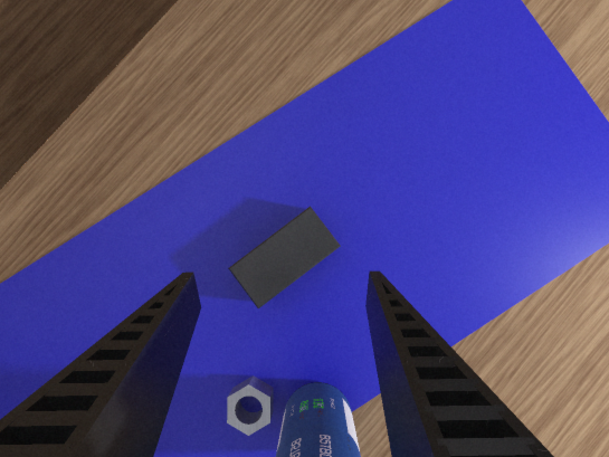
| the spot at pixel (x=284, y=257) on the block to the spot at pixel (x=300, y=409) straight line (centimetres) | 10 |
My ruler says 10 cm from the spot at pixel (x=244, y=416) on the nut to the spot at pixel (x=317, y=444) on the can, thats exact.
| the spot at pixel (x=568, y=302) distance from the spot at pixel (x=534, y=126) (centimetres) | 15 |
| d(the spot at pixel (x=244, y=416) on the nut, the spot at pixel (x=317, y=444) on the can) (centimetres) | 10 |
